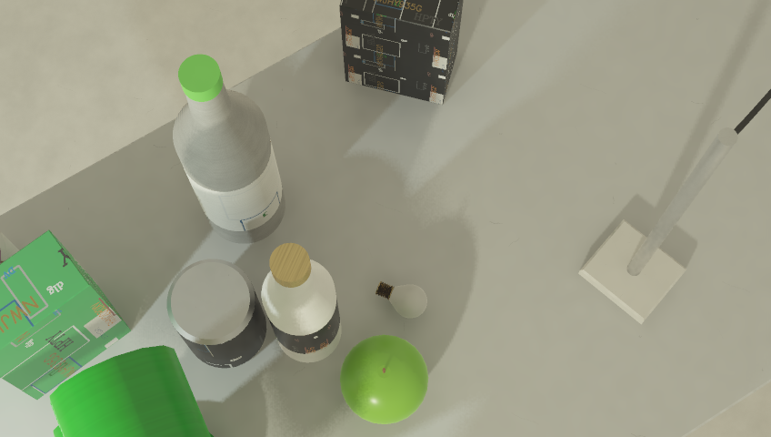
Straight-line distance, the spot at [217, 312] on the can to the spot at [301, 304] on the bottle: 3.8 inches.
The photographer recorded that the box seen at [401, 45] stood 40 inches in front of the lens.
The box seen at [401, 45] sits 40 inches from the camera.
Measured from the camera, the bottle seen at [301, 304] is 35.2 inches away.
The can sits 37.4 inches from the camera.
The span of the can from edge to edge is 2.6 inches.
